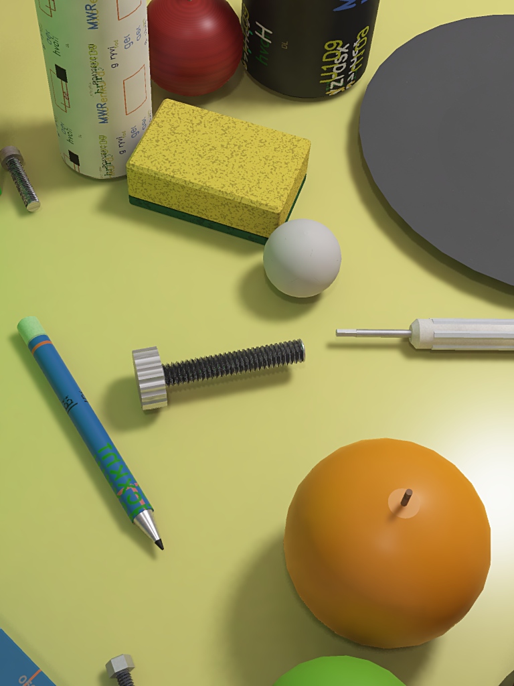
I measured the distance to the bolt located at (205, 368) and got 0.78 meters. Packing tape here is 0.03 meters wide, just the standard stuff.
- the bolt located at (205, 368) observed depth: 0.78 meters
